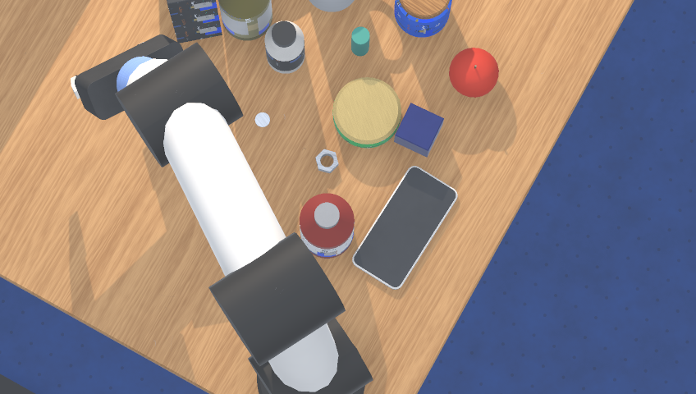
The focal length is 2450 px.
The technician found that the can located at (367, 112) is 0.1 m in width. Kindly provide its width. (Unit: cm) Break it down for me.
Physical span = 10.0 cm (your figure)
No estimate is needed, so the answer is 10.0 cm.
